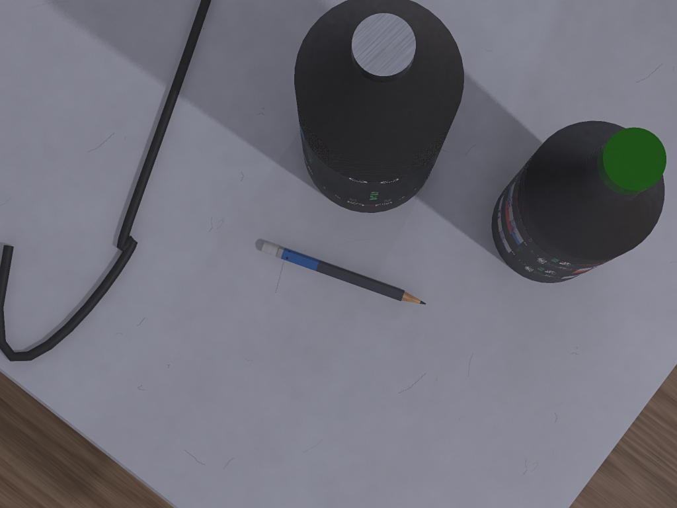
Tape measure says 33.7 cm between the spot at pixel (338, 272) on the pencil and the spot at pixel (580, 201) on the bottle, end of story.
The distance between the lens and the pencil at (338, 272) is 136.7 cm.
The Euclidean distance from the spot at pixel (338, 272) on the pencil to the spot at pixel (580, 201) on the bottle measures 33.7 cm.
